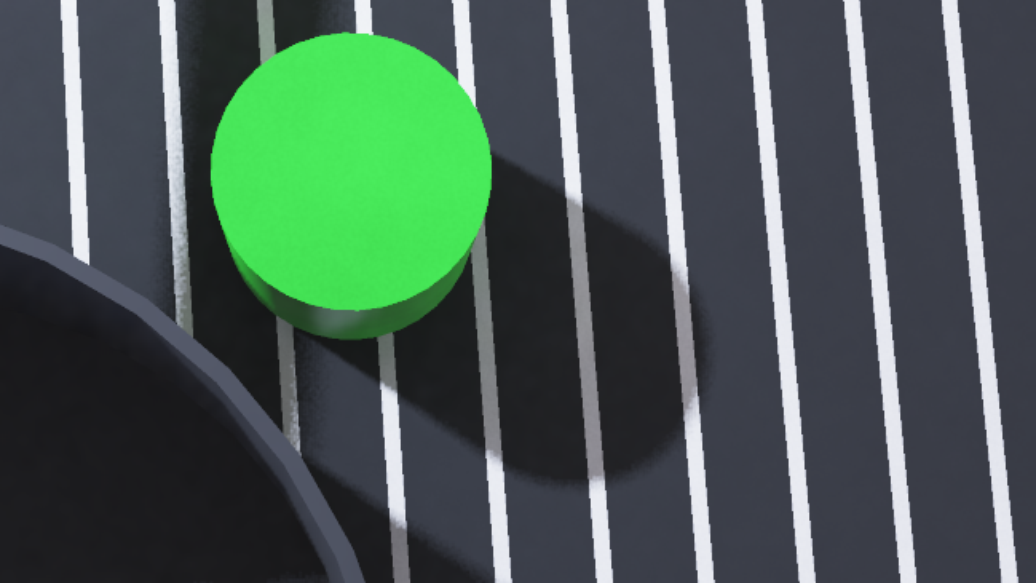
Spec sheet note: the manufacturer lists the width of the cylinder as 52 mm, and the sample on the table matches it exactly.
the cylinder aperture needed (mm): 52
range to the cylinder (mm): 464
